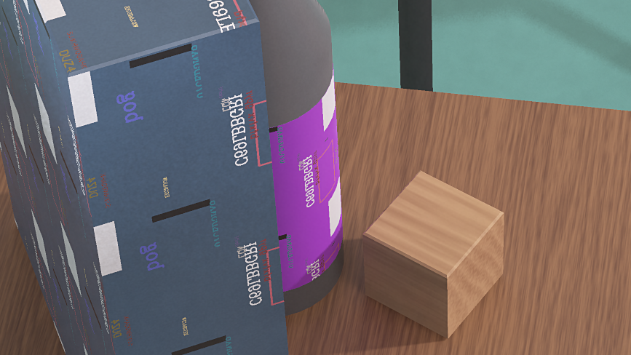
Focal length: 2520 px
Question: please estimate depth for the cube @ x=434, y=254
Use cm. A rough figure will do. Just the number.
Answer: 93

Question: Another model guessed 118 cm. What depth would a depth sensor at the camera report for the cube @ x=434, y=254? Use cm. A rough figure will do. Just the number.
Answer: 93

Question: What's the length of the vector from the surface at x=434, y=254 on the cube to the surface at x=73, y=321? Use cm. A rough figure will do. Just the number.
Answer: 14

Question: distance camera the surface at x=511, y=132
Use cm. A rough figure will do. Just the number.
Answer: 102

